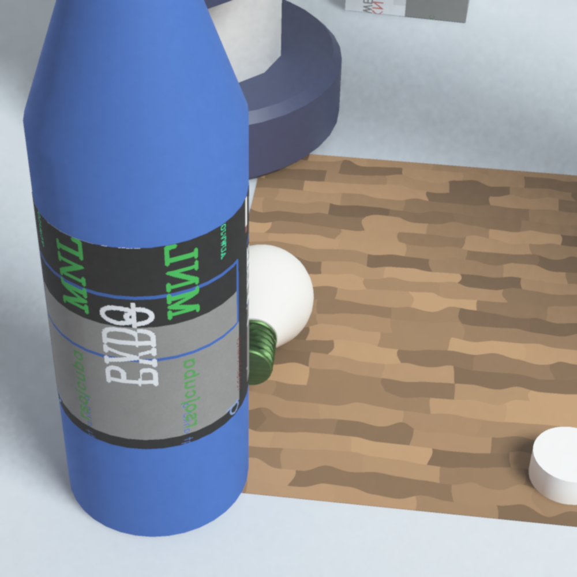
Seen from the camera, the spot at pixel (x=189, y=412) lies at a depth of 373 mm.
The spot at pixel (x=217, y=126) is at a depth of 324 mm.
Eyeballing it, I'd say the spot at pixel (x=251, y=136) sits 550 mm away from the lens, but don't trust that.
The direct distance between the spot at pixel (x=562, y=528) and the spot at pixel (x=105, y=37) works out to 218 mm.
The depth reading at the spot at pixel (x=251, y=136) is 542 mm.
